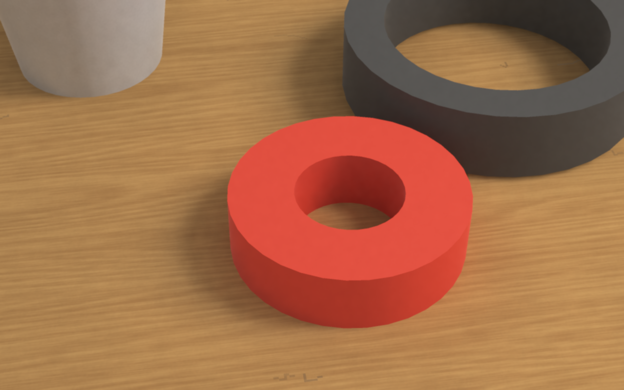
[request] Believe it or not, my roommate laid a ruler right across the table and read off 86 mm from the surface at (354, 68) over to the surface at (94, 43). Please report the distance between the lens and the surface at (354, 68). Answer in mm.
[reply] 346 mm
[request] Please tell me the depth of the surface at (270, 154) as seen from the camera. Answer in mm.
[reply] 313 mm
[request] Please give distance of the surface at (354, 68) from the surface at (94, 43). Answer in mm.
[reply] 86 mm
